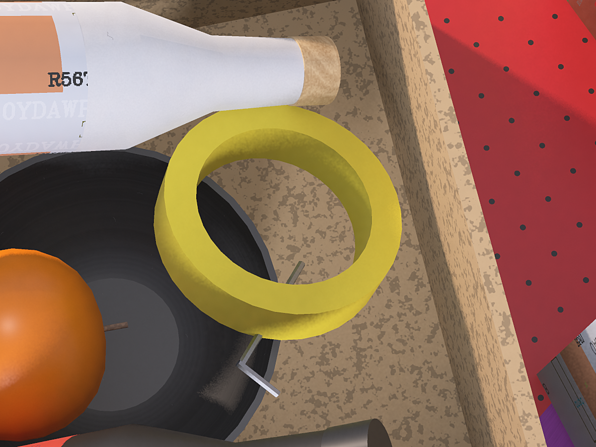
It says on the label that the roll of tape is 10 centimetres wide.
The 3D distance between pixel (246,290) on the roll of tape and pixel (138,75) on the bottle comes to 9 centimetres.
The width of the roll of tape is 10 centimetres.
